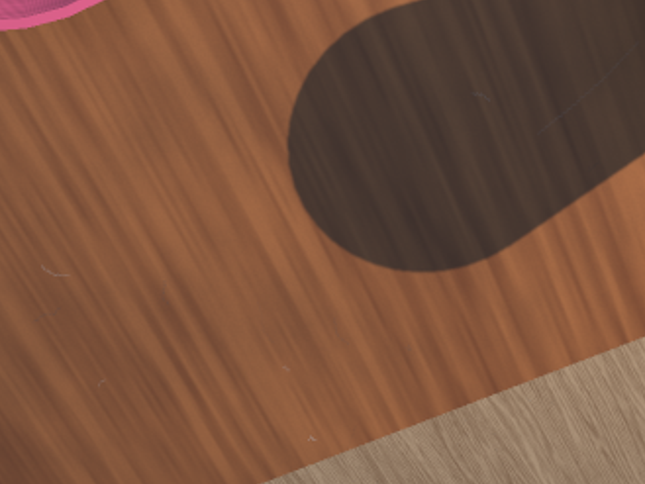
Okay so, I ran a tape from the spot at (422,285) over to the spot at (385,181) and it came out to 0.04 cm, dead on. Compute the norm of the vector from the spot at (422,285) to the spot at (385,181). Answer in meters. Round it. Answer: That 0.04 cm doesn't fit this picture. I'd estimate 0.04 metres.
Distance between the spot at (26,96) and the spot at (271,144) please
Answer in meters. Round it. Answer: 0.08 metres
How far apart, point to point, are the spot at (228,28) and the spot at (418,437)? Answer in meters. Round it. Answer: 1.11 metres
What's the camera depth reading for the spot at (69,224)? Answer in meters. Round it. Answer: 0.36 metres
